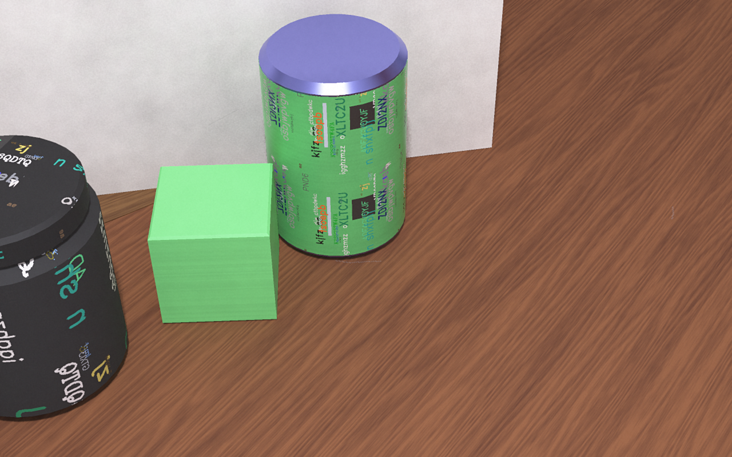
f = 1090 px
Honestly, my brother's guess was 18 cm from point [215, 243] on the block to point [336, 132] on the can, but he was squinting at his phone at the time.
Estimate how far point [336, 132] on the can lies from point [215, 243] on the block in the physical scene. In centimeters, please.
7.9 cm
